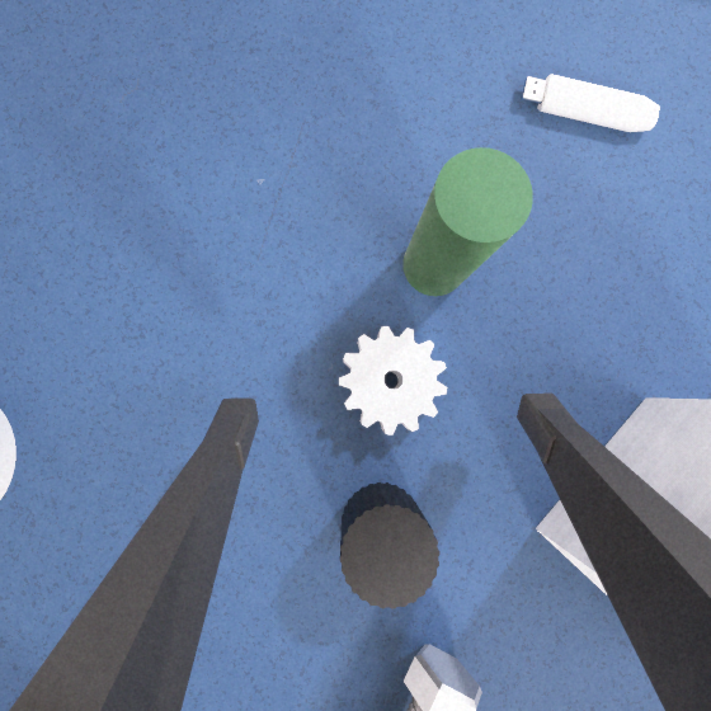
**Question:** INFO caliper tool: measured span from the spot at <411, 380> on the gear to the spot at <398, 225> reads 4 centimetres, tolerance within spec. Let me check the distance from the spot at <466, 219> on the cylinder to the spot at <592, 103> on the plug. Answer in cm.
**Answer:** 6.7 centimetres

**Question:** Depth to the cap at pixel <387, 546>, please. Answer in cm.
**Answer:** 7.3 centimetres

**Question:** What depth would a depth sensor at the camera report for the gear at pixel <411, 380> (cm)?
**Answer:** 8.6 centimetres

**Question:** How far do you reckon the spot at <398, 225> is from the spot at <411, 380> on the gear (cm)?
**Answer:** 4 centimetres

